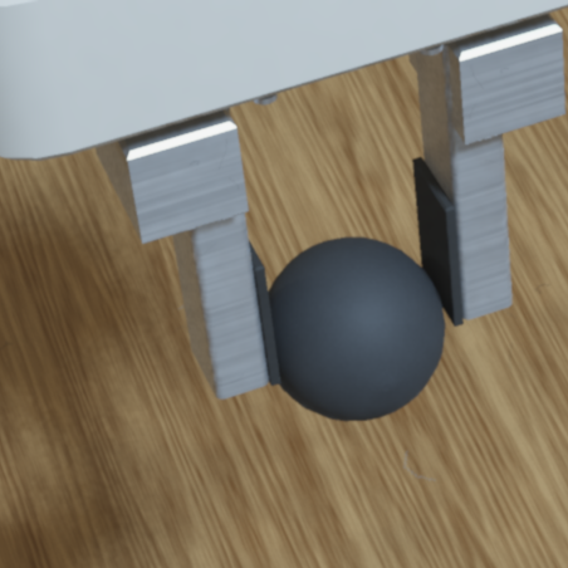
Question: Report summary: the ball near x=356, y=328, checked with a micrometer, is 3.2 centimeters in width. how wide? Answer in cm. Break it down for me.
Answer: Actual size = 3.2 cm (given)
Answer: 3.2 cm
